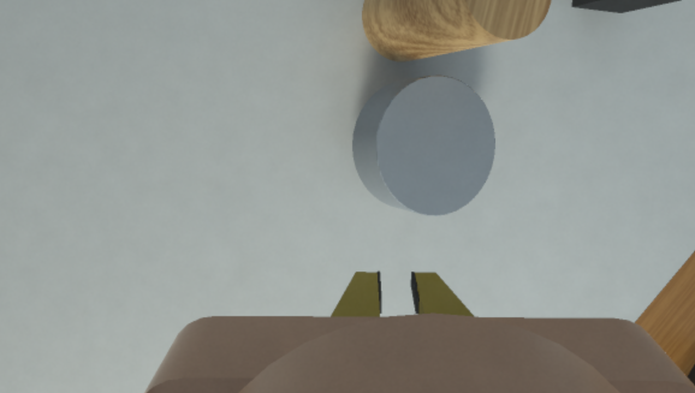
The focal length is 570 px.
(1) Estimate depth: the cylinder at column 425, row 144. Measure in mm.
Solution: 221 millimetres
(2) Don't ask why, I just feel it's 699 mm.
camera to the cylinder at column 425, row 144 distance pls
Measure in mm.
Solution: 221 millimetres
